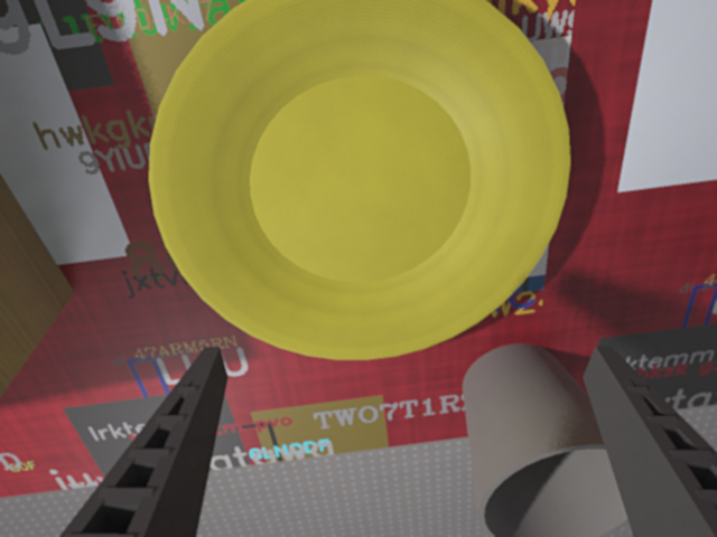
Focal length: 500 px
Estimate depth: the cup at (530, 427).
About 23.7 centimeters
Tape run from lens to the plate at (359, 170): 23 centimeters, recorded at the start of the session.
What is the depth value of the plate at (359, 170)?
23 centimeters
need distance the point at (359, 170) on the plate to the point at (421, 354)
About 12.3 centimeters
